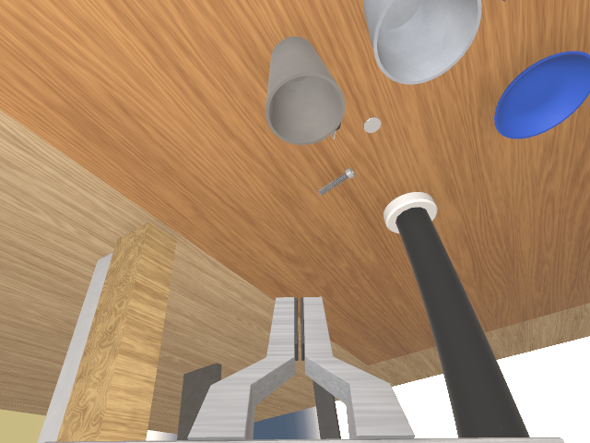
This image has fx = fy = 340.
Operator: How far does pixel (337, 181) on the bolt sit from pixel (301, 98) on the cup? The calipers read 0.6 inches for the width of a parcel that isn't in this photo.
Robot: Just about 6.6 inches.
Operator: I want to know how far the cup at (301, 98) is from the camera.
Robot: It's about 15.1 inches away.
